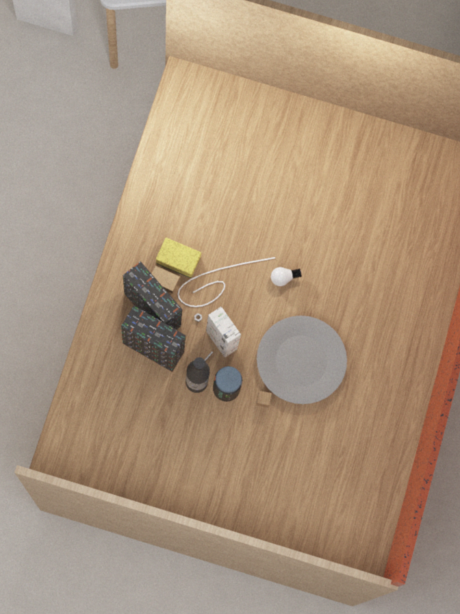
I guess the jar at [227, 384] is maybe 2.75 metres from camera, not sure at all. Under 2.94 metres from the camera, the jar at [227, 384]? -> No.
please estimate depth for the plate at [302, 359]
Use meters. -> 3.75
